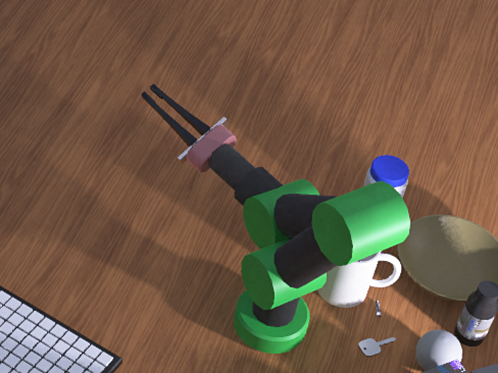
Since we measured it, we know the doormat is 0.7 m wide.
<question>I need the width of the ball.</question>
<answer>0.06 m</answer>
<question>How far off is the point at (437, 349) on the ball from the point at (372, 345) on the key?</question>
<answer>0.1 m</answer>
